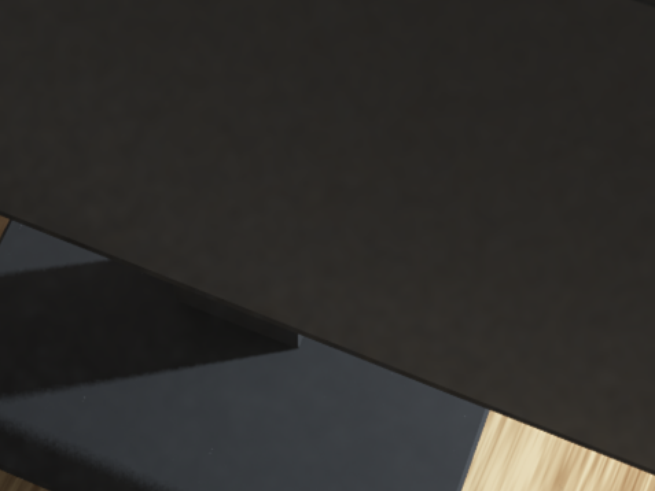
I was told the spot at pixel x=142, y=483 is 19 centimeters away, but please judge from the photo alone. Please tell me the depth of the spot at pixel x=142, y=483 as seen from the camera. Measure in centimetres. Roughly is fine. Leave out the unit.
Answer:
54
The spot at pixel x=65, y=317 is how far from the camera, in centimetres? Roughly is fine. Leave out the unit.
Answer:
56
